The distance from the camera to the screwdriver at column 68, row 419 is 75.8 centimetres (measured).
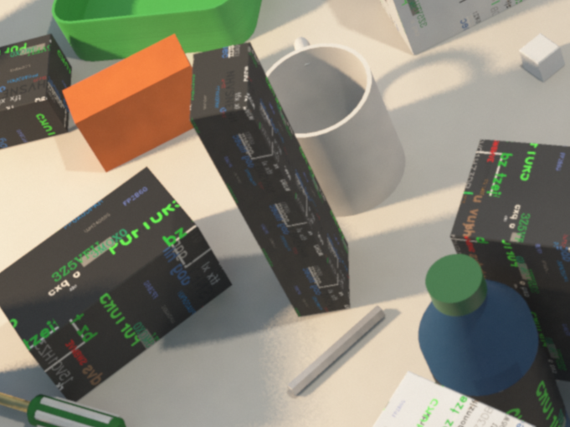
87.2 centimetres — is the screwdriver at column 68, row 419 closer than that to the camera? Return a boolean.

true

